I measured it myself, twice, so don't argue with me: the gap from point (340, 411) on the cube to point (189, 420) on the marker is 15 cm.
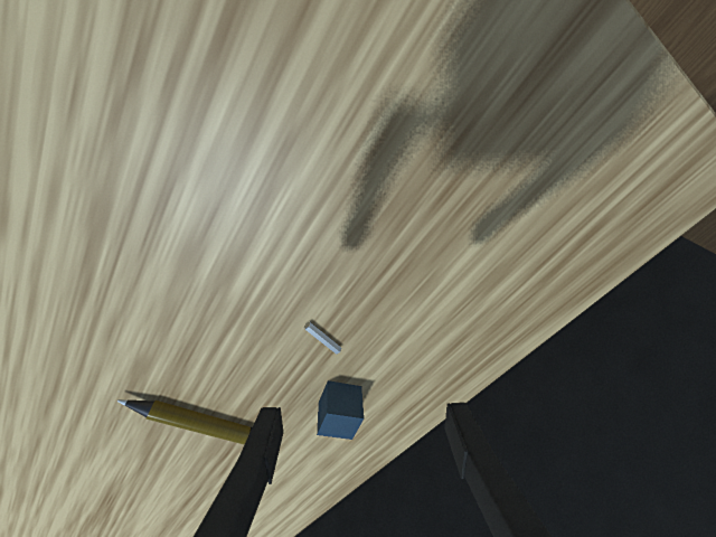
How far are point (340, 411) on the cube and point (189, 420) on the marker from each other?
15 cm
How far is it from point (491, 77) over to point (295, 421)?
About 34.7 cm
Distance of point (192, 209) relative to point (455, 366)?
About 26.3 cm
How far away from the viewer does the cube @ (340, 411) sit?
About 29.5 cm
